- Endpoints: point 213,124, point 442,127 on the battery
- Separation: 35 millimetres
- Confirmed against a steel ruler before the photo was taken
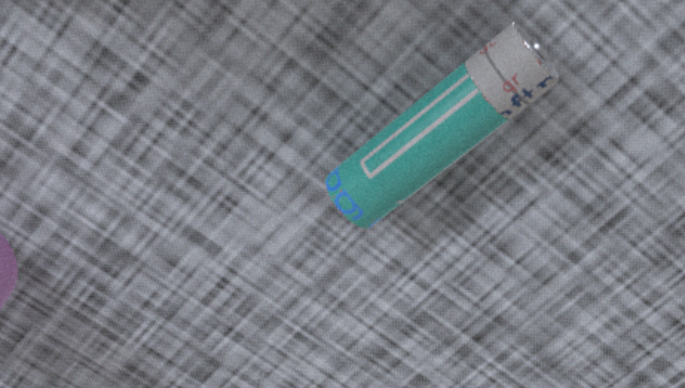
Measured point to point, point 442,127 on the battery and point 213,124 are 35 millimetres apart.
